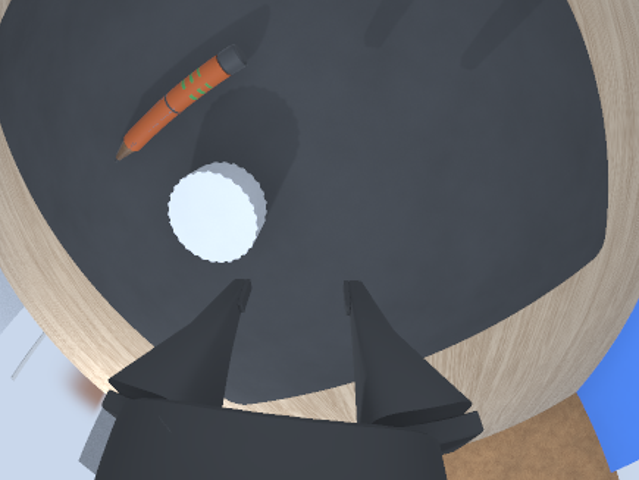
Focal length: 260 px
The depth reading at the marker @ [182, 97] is 3.7 inches.
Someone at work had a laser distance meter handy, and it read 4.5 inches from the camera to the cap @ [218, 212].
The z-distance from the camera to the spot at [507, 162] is 4.4 inches.
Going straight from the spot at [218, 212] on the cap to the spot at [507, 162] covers 6.1 inches.
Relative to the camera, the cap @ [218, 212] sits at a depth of 4.5 inches.
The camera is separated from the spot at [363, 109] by 4.2 inches.
